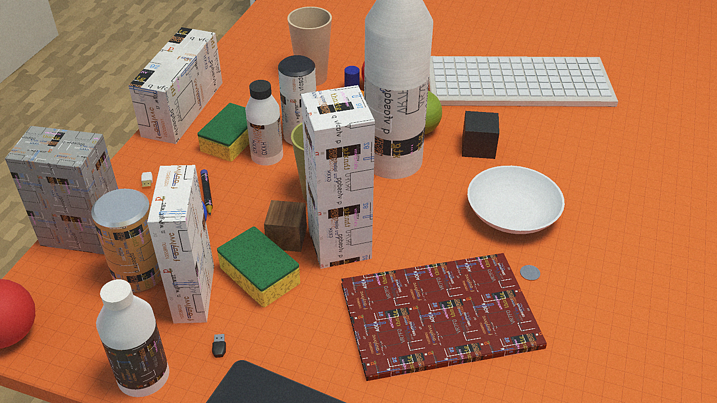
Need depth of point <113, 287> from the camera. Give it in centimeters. 76.9 cm
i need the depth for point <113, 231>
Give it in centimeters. 87.6 cm
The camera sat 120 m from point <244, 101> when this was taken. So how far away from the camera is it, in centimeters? I think there's been a mix-up: it looks like 125 cm, not 120 m.
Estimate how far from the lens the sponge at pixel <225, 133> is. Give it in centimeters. 113 cm
